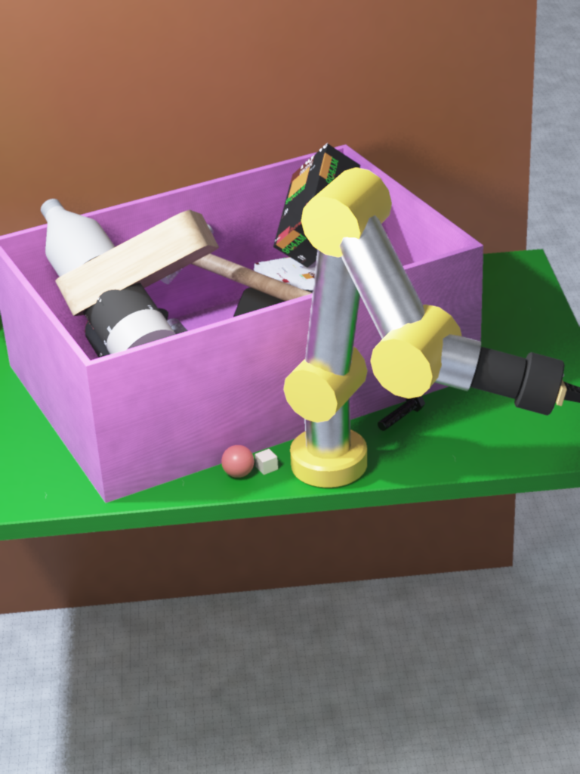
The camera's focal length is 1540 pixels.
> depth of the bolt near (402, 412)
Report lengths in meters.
approximately 2.2 m
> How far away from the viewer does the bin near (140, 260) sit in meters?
approximately 2.07 m
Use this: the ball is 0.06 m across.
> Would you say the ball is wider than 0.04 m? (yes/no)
yes
